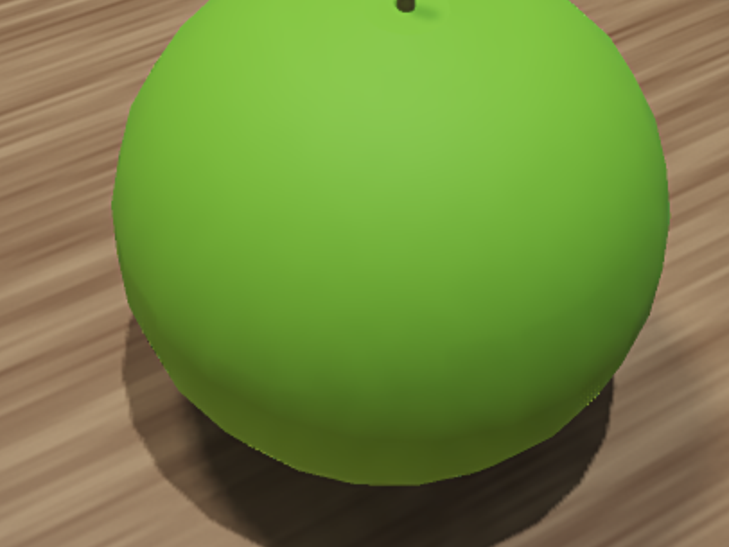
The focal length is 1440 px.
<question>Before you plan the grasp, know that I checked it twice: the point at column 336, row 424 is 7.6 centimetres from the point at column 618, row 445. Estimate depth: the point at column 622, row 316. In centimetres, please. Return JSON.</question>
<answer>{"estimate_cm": 22.7}</answer>
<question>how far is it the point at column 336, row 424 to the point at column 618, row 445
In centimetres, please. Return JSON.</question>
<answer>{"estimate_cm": 7.6}</answer>
